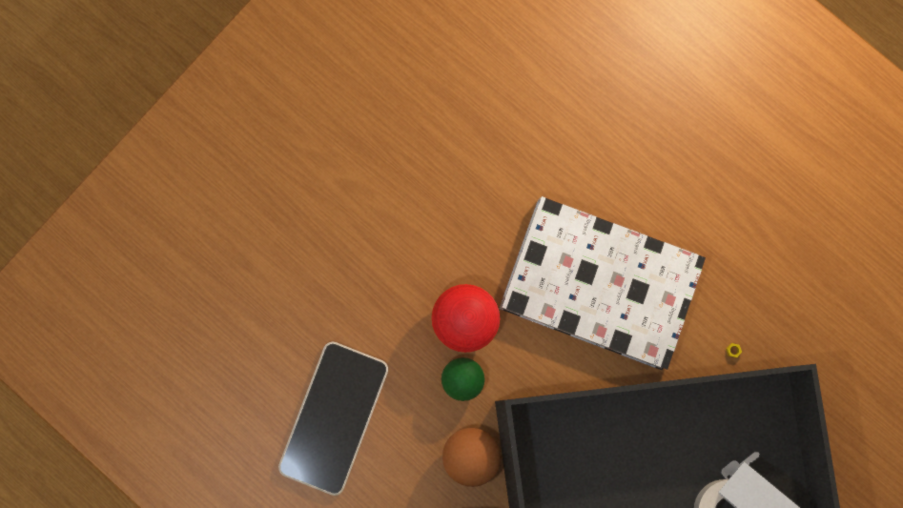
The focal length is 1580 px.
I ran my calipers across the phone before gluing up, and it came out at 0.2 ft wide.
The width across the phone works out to 0.2 ft.
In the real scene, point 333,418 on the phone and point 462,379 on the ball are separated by 0.4 ft, point to point.
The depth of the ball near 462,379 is 4.7 ft.
